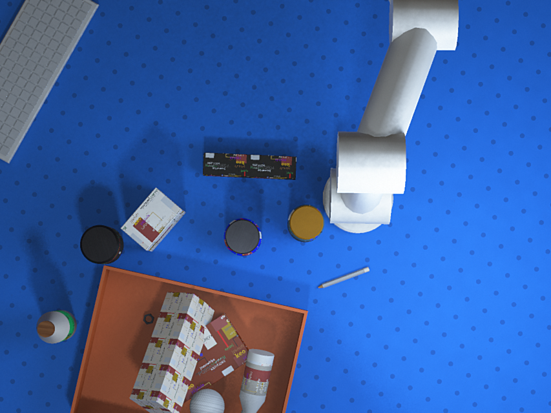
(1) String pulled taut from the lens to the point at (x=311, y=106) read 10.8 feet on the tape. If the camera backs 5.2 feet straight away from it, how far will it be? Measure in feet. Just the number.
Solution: 16
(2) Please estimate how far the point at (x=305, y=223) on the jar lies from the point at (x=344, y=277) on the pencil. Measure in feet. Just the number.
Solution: 0.6
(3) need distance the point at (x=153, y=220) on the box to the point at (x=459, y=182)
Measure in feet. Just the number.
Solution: 2
